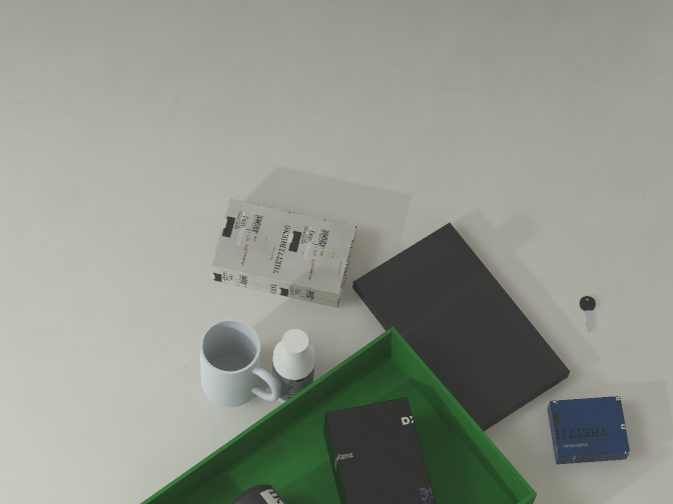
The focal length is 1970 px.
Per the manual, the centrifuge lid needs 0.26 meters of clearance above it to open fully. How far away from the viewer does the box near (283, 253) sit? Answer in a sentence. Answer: The range from the camera to the box near (283, 253) is 2.41 meters.
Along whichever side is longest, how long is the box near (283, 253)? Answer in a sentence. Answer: The span of the box near (283, 253) along its longest direction is 0.16 meters.
